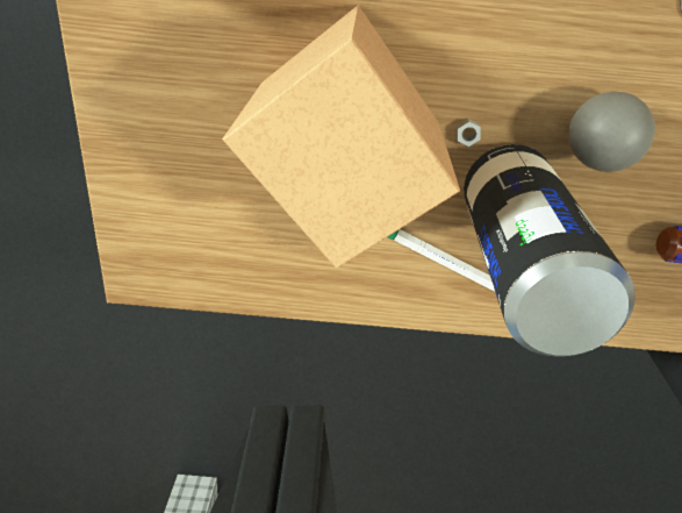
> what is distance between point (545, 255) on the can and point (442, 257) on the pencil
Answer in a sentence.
It comes to 141 millimeters.
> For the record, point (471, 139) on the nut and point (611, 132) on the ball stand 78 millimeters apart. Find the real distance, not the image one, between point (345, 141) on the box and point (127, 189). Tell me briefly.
Straight line: 193 millimeters.
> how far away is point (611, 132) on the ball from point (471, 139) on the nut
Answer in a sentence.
I get 78 millimeters.
